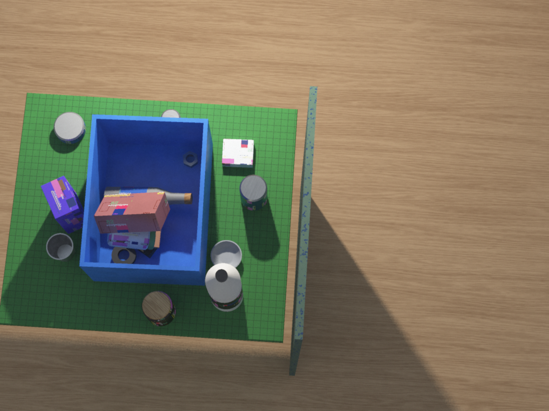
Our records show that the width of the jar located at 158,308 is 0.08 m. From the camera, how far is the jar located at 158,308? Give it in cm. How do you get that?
Physical size = 8.0 cm, as given
Endpoints: (146, 316), (171, 300)
Apparent size = √((171 - 146)² + (316 - 300)²) = 30 px
Focal length ≈ 1080 px
Distance from the camera = focal length · physical size / apparent size = 1080 · 8.0 / 30 = 288.0 cm
